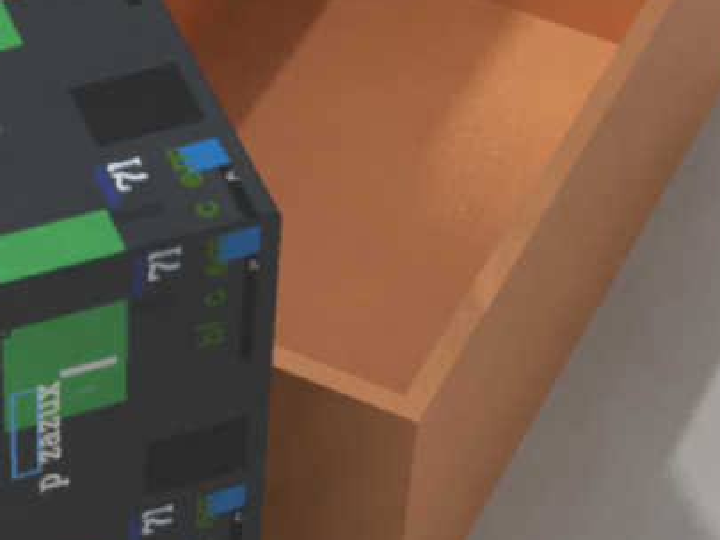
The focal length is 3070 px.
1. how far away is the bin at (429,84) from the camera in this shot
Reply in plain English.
Close to 80.9 cm.
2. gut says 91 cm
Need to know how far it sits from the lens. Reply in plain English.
80.9 cm from the camera.
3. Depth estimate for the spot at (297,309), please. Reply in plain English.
Depth: 75.2 cm.
